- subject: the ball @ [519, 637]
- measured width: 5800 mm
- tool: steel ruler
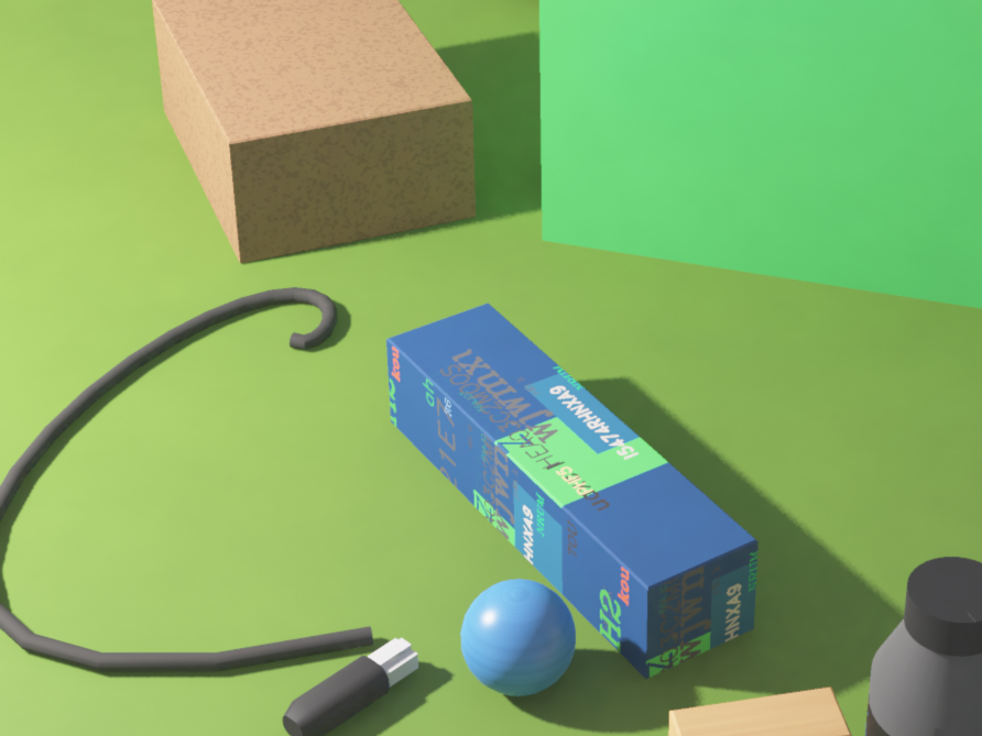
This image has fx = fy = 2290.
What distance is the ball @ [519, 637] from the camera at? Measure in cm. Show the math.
5800 mm can't be right, so I'll go by the picture.
True size ≈ 3.9 cm
Edges: (461, 638), (575, 638)
Size in pixels = 575 − 461 = 114 px
Depth = focal length × true size / size in pixels = 2290 × 3.9 / 114 = 78.3 cm
